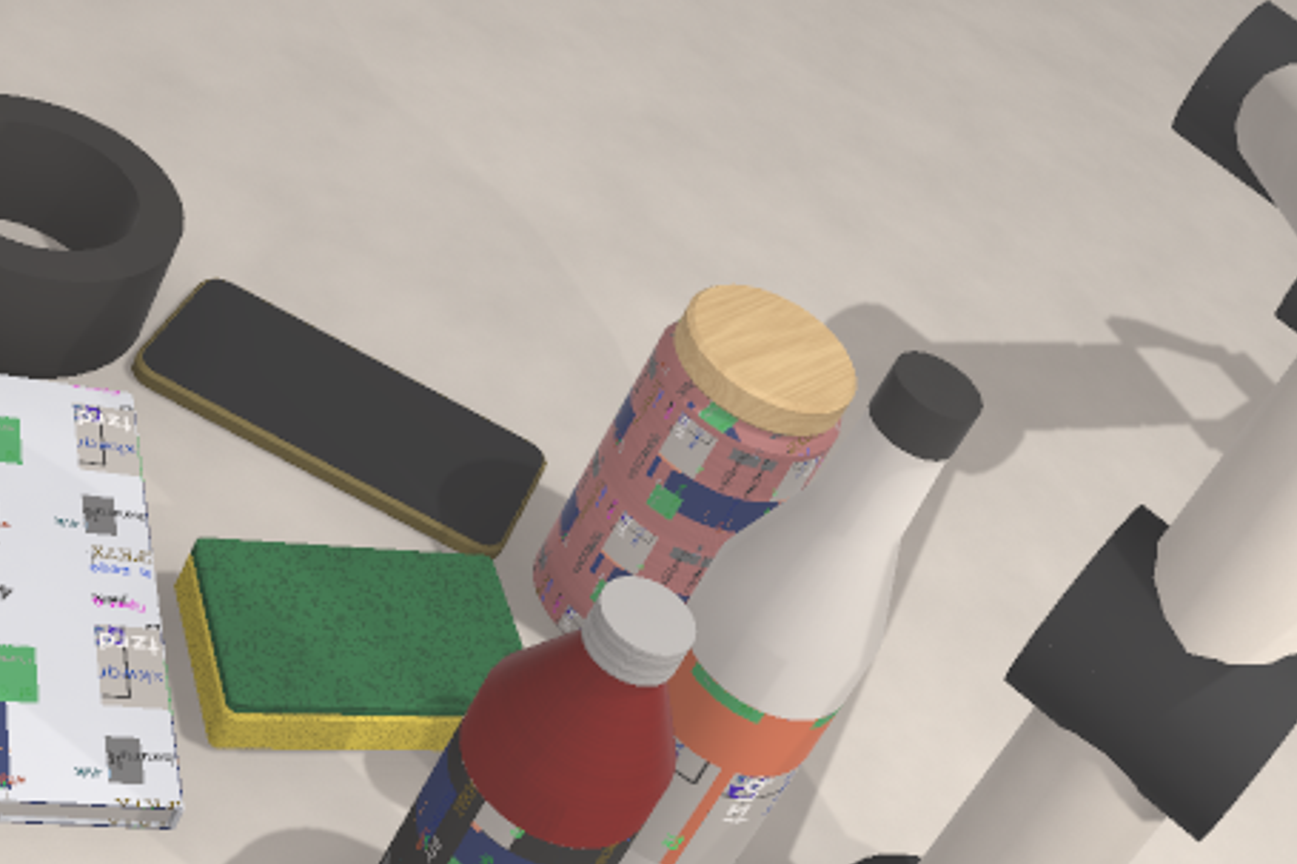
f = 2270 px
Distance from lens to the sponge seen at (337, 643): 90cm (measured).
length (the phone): 18.1cm.
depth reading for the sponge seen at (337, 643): 90cm.
